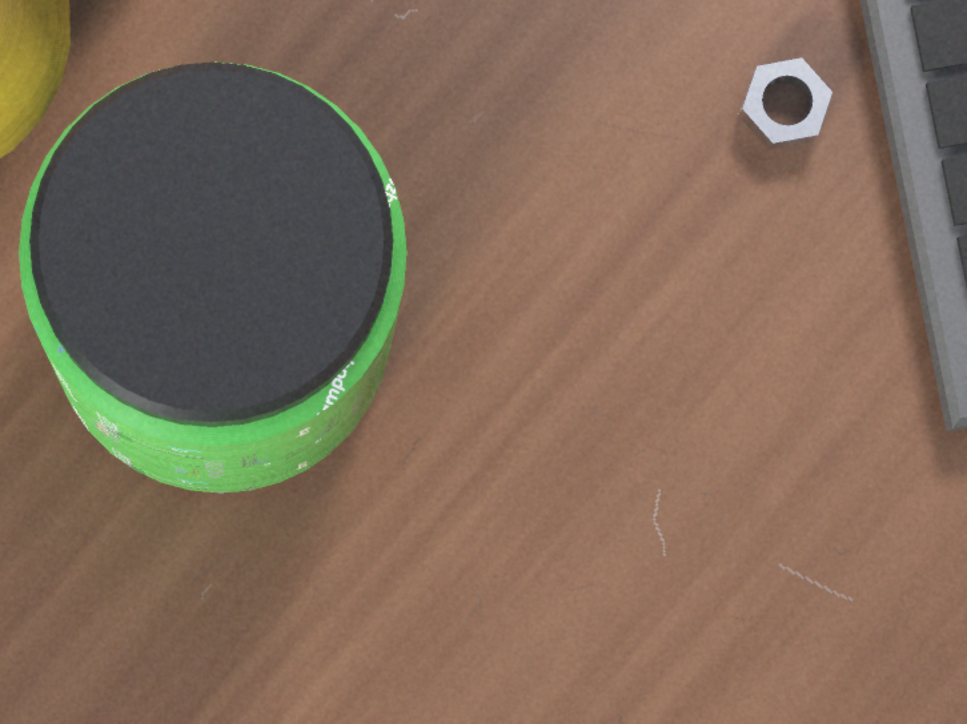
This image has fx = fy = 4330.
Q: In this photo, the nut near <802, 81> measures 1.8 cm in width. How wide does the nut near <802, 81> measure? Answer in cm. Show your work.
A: True size ≈ 1.8 cm, as given
There's nothing to calculate: the width is 1.8 cm.
